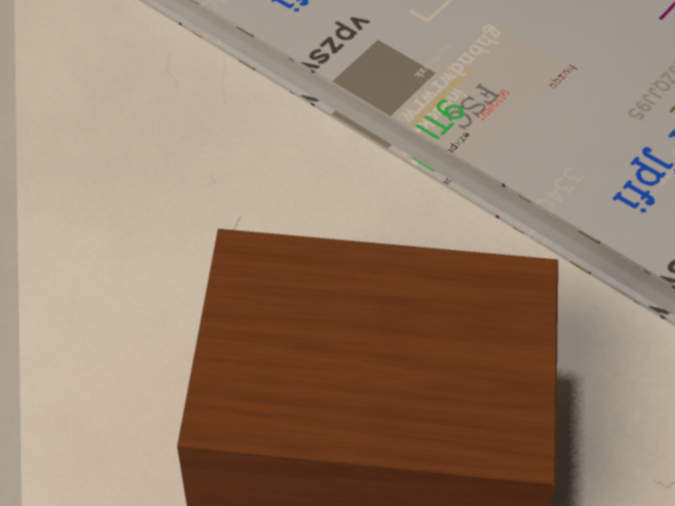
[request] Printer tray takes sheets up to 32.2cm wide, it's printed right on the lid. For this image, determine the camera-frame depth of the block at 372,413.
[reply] 20.7cm
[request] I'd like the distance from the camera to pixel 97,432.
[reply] 25.5cm
